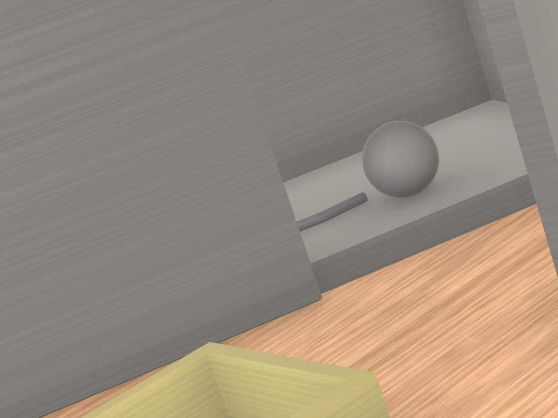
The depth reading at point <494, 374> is 54 centimetres.
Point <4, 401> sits 64 centimetres from the camera.
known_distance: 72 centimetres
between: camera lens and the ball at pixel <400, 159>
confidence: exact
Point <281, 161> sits 86 centimetres from the camera.
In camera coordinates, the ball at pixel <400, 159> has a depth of 72 centimetres.
